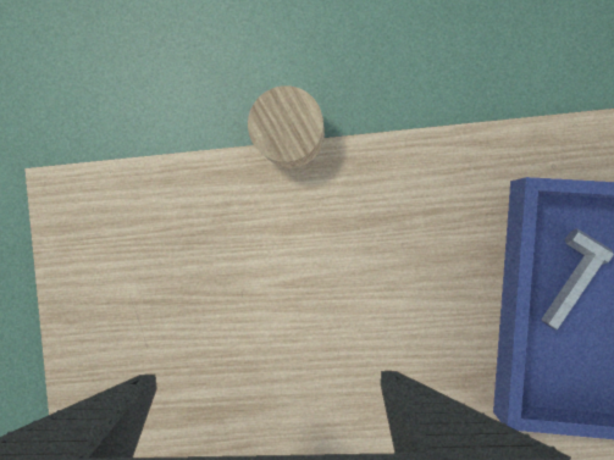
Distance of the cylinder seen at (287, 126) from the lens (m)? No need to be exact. 0.22
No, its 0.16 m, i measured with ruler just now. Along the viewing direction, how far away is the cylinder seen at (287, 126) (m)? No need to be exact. 0.16
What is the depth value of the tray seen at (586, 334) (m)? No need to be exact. 0.17
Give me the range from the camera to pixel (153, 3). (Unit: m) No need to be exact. 0.18
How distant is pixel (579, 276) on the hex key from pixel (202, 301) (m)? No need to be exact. 0.14
